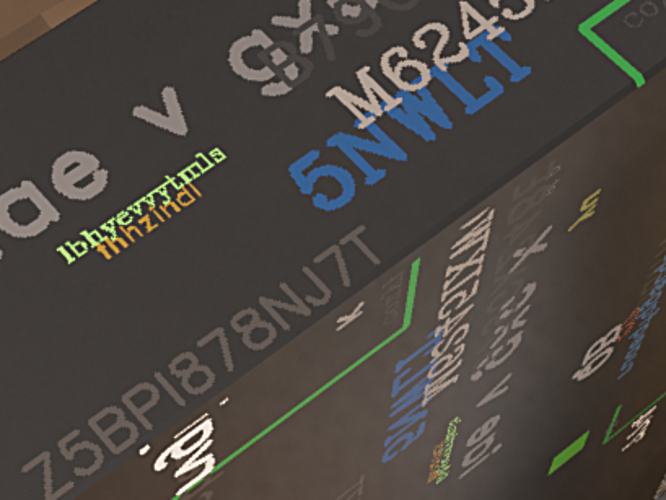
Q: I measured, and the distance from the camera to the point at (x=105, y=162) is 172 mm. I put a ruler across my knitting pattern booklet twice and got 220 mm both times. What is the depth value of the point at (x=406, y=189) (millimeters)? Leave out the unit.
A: 172
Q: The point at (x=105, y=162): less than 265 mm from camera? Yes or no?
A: Yes
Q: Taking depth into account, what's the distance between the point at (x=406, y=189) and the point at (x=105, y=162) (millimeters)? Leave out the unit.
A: 29
